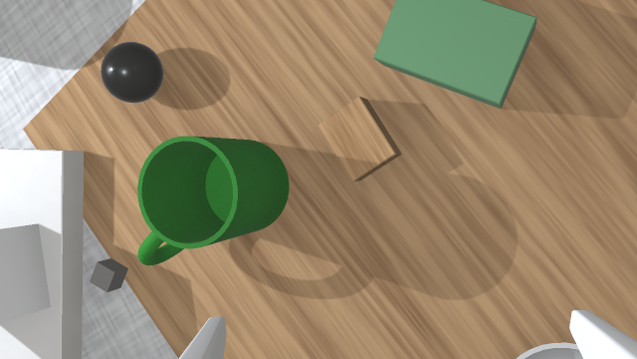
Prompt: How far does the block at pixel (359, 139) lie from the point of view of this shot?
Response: 384 mm.

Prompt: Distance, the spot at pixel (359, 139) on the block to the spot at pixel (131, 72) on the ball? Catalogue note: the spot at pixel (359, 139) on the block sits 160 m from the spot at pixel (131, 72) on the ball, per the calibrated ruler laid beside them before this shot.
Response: I think there's been a mix-up: it looks like 163 mm, not 160 m.

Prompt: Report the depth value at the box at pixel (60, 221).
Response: 455 mm.

